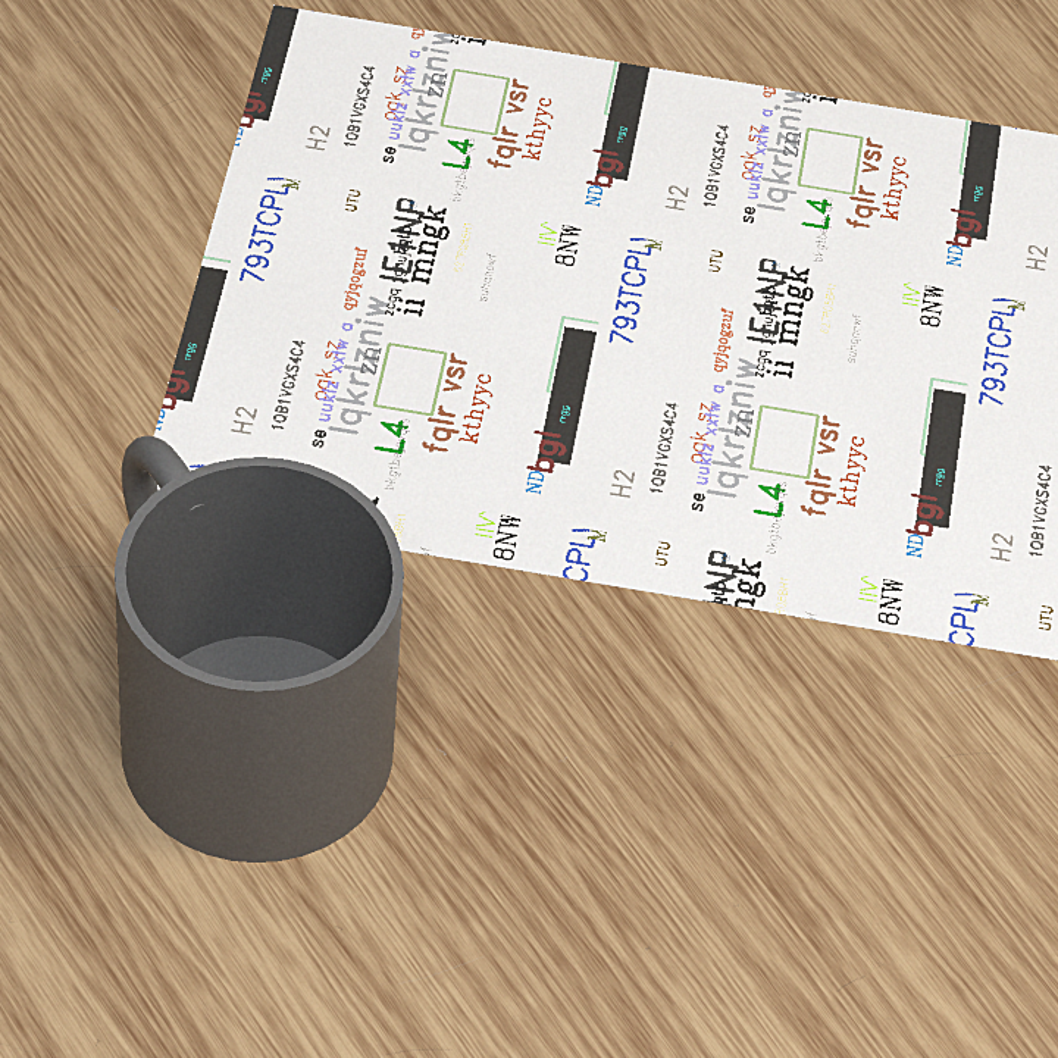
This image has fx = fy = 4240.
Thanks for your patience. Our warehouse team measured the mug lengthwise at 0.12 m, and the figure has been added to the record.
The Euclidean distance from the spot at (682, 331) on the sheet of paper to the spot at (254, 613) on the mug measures 0.19 m.
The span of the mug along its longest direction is 0.12 m.
